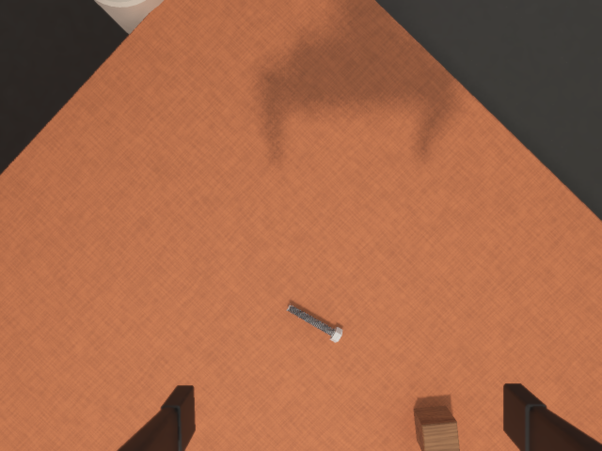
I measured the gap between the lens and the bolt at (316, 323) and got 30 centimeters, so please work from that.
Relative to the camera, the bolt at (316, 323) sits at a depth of 30 centimeters.
